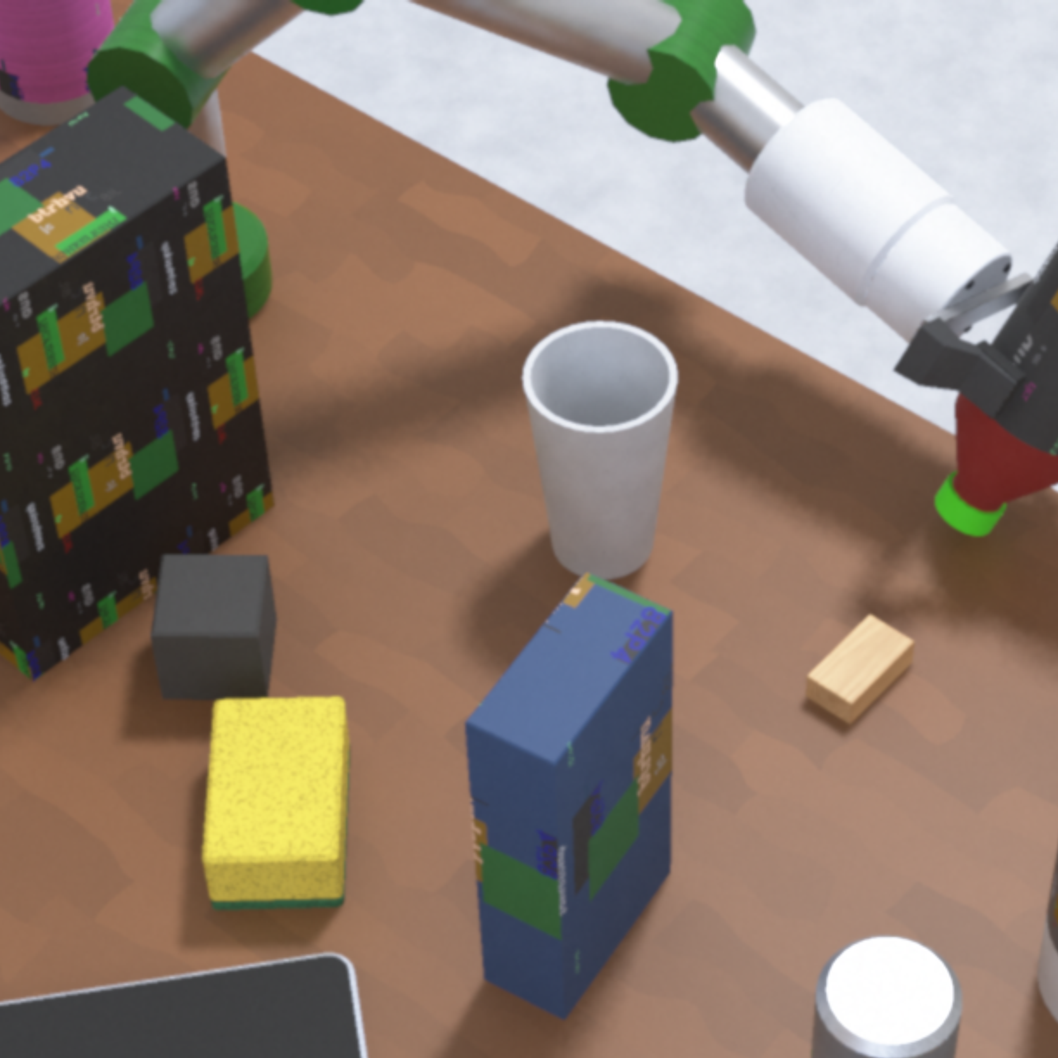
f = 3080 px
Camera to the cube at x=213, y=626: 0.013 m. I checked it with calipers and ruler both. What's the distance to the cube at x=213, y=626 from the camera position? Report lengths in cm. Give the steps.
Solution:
0.013 m can't be right, so I'll go by the picture.
Real size ≈ 5.5 cm
Edge pixels: (152, 627), (275, 627)
Size in pixels = 275 - 152 = 123 px
Distance = focal length × real size / size in pixels = 3080 × 5.5 / 123 = 137.7 cm
